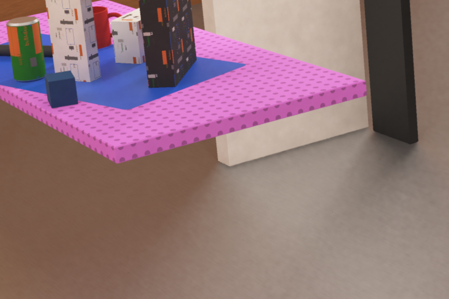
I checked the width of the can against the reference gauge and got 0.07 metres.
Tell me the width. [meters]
0.07 metres
